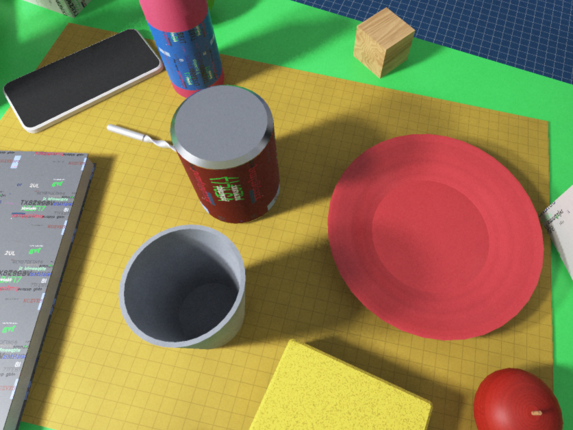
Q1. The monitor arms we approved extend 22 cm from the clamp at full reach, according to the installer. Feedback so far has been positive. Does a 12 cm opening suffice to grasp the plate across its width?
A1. no

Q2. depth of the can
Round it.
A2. 33 cm

